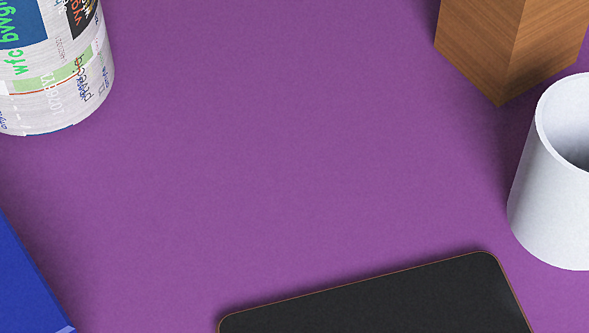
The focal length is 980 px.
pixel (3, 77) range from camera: 50 cm
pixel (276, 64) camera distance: 58 cm
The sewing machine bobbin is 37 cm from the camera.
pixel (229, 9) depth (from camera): 61 cm
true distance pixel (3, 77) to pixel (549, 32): 29 cm
